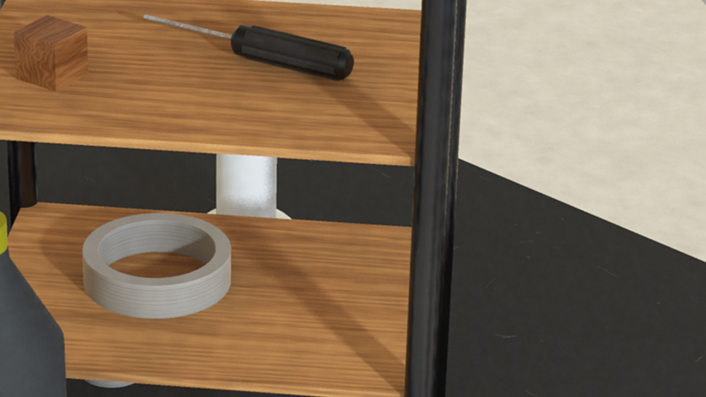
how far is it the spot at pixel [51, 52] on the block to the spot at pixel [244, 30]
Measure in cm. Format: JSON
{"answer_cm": 12}
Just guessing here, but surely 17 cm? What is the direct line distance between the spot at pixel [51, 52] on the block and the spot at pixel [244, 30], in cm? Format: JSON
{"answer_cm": 12}
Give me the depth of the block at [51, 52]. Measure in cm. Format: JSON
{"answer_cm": 138}
